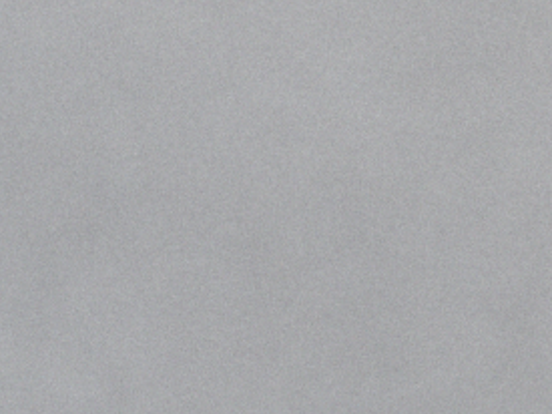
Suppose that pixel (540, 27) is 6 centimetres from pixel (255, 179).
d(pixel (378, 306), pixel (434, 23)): 5 centimetres.
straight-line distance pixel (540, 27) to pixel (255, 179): 6 centimetres.
